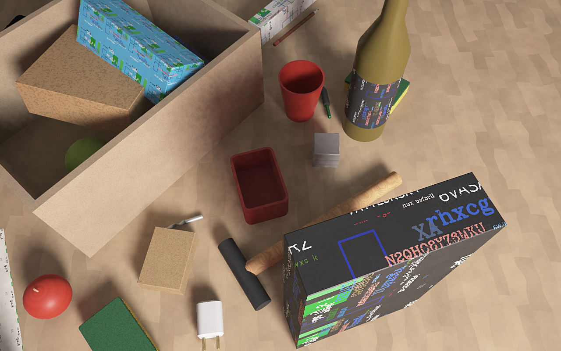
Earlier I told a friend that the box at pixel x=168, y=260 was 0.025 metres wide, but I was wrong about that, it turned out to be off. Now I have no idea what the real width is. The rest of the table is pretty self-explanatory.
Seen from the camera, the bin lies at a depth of 0.701 metres.
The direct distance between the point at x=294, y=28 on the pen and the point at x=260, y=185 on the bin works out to 0.372 metres.
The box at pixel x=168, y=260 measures 0.068 metres across.
